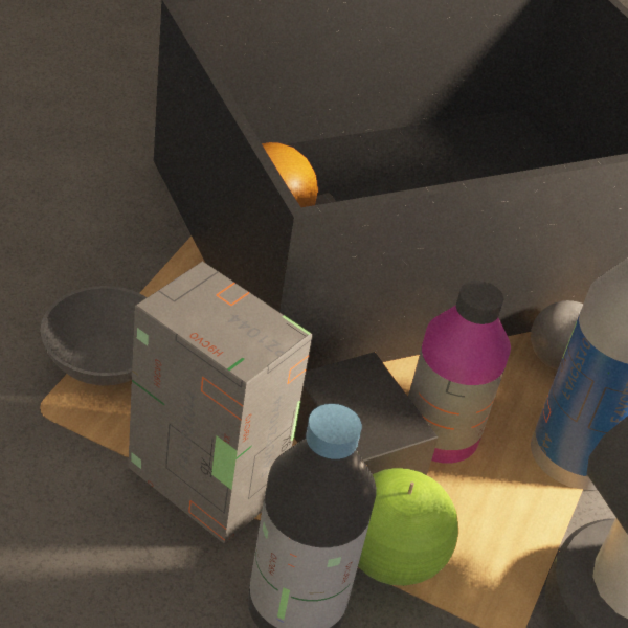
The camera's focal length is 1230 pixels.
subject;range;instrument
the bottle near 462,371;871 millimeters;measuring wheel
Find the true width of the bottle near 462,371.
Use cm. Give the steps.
Distance from the camera ≈ 87.1 cm (from the question)
Endpoints: (419, 357), (498, 384)
Size in the image = √((498 - 419)² + (384 - 357)²) = 83 px
Physical size = distance from the camera × size in the image / focal length = 87.1 × 83 / 1230 = 5.9 cm
